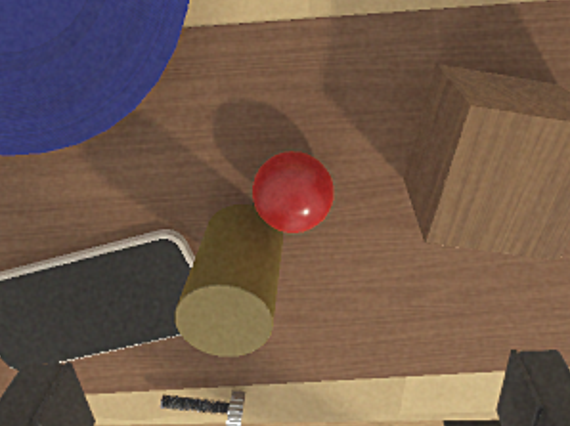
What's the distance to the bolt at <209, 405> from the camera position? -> 331 millimetres
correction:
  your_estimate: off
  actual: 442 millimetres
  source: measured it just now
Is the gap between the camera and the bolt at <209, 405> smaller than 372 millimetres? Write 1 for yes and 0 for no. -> 0
